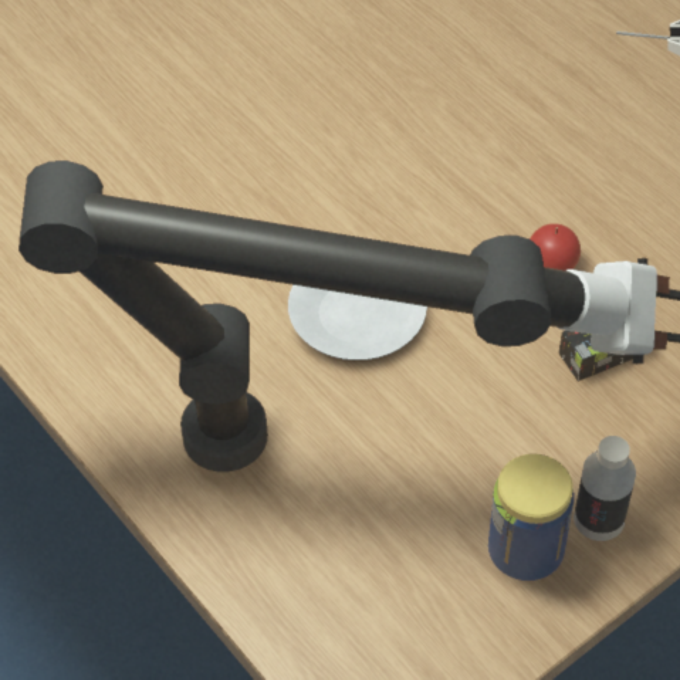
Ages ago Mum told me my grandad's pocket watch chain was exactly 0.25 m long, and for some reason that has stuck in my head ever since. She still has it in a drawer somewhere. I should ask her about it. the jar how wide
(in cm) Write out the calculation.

Depth ≈ 153.5 cm
Opposite edges: (492, 510), (569, 523)
Apparent size = √((569 − 492)² + (523 − 510)²) = 78 px
Focal length ≈ 1620 px
True size = depth × apparent size / focal length = 153.5 × 78 / 1620 = 7.4 cm
